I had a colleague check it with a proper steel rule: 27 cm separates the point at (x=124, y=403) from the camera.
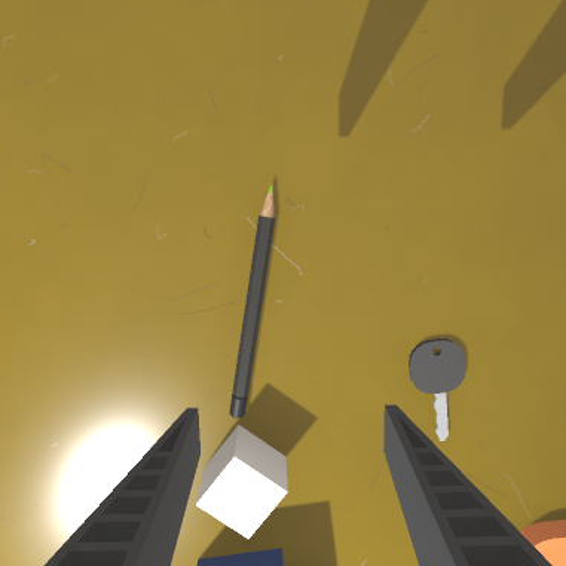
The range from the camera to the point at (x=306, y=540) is 28.9 cm.
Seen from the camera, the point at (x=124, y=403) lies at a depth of 27 cm.
